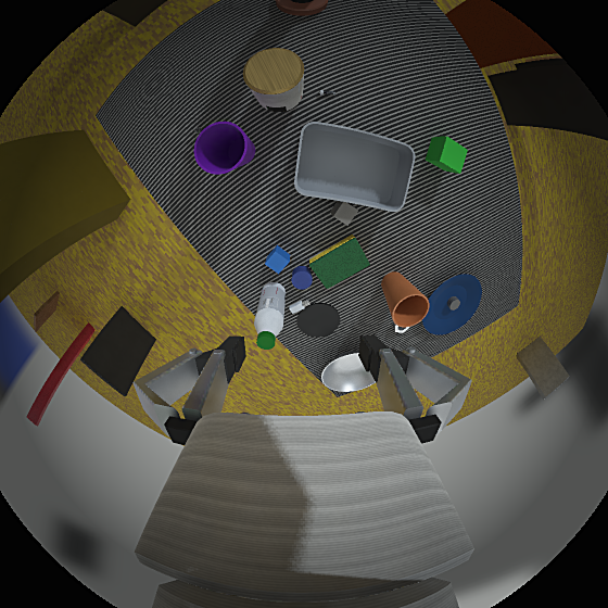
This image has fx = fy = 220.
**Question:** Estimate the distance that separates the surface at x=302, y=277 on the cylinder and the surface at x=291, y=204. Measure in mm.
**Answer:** About 138 mm.

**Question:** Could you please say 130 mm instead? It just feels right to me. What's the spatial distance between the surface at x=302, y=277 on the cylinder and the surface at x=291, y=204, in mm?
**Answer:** About 138 mm.

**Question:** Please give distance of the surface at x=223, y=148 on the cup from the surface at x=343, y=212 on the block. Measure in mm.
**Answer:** About 223 mm.

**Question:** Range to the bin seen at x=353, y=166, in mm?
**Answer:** About 319 mm.

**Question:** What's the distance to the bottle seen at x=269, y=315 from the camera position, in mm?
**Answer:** About 367 mm.

